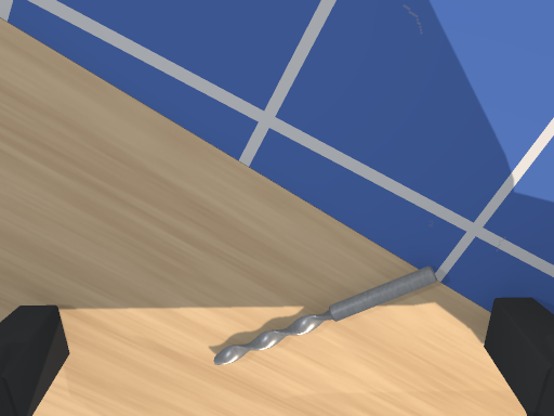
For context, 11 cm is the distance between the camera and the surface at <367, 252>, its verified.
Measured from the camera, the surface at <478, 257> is 11.1 cm away.
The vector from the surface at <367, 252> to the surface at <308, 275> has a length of 1.6 cm.
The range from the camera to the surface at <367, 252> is 11 cm.
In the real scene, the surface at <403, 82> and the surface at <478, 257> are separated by 4.8 cm, point to point.
